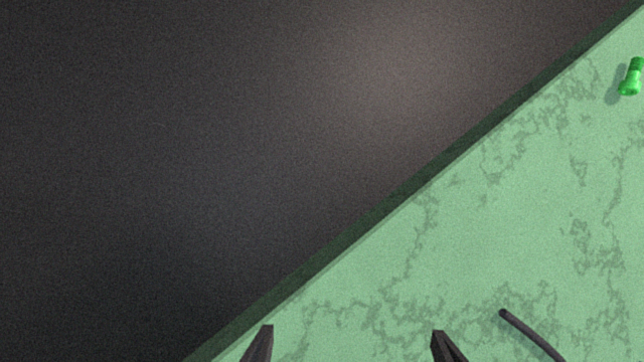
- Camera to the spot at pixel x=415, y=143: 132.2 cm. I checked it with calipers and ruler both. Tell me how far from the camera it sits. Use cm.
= 132.2
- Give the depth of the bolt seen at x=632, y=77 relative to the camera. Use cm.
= 33.9
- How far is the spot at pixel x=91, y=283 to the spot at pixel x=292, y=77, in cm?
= 82.2
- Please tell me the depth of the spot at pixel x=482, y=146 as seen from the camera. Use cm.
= 29.6
